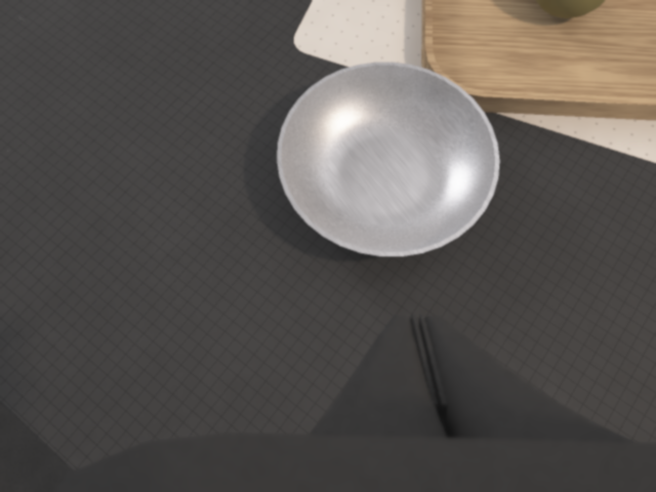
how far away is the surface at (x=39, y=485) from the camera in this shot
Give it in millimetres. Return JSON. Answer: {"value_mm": 936}
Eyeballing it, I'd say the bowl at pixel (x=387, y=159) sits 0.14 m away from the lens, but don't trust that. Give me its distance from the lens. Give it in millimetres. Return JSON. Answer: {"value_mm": 398}
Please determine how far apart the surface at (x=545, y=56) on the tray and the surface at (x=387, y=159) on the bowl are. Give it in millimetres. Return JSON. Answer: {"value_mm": 167}
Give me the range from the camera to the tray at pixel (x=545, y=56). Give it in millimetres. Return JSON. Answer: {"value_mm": 431}
